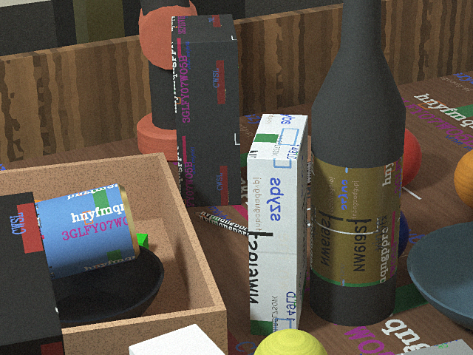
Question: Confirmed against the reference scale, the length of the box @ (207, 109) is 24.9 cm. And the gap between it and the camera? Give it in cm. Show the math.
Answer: Physical span ~ 24.9 cm, as given
Opposite edges: (203, 15), (211, 205)
Apparent span = sqrt((211 - 203)**2 + (205 - 15)**2) = 190 px
Focal length ~ 950 px
Depth = focal length * physical span / apparent span = 950 * 24.9 / 190 = 124.5 cm
